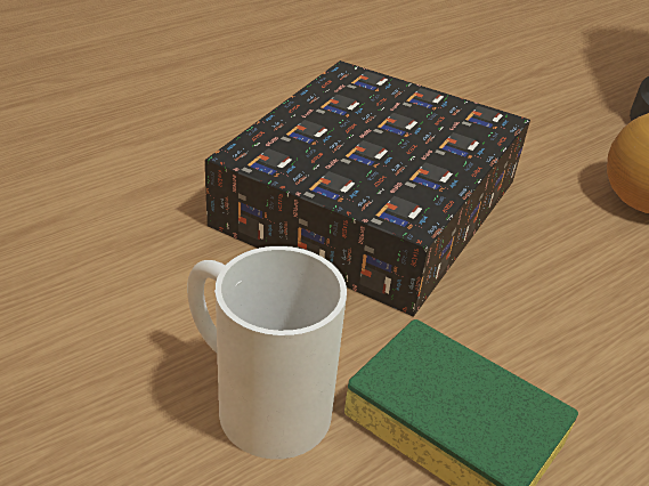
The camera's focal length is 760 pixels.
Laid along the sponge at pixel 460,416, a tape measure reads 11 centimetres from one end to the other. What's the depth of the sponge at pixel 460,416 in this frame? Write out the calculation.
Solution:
Actual size = 11.0 cm (given)
Endpoints: (375, 354), (545, 469)
Apparent size = sqrt((545 - 375)**2 + (469 - 354)**2) = 205 px
Distance = focal length * actual size / apparent size = 760 * 11.0 / 205 = 40.8 cm
